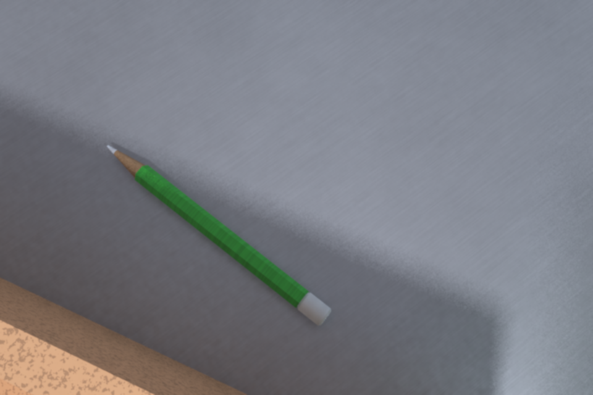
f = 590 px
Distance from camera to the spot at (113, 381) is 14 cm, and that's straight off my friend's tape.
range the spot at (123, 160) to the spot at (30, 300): 7.3 cm
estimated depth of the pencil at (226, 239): 25 cm
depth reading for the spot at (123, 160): 26.2 cm
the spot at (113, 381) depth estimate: 14 cm
